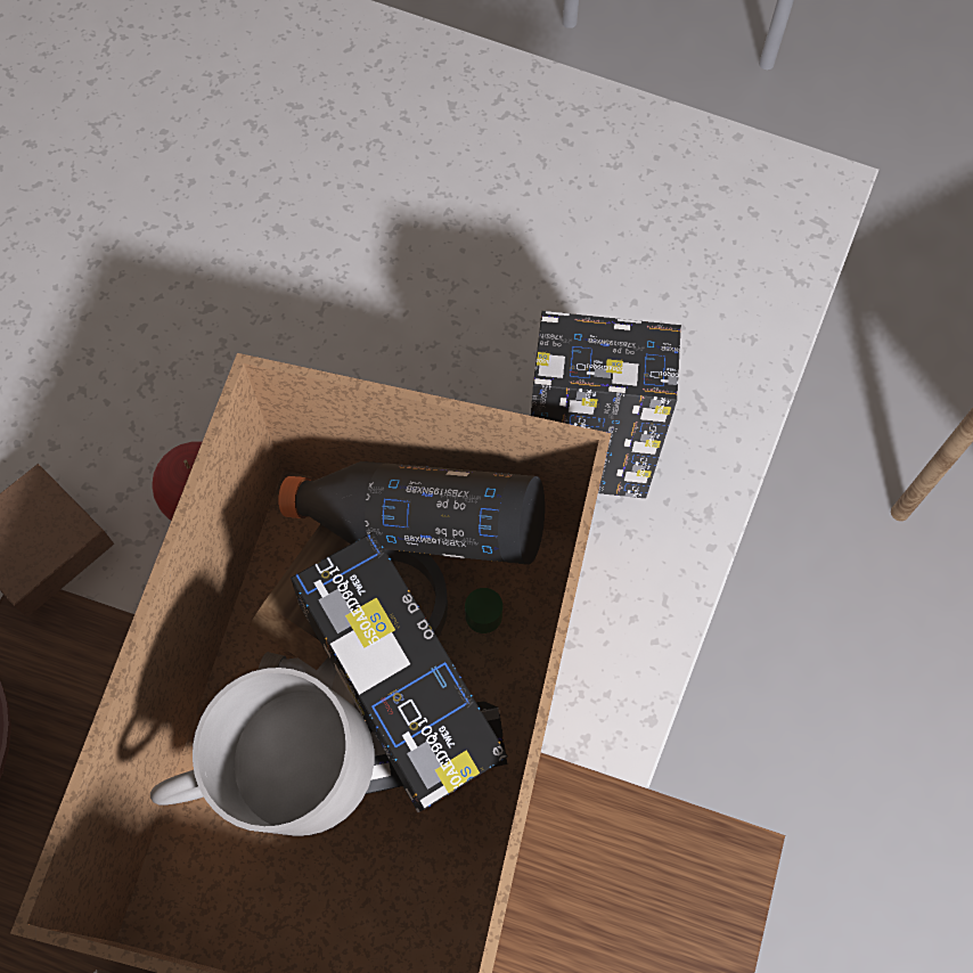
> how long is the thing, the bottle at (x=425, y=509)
19.2 centimetres.
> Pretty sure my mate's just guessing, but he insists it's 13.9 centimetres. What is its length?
19.2 centimetres.
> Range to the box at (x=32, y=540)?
87.1 centimetres.
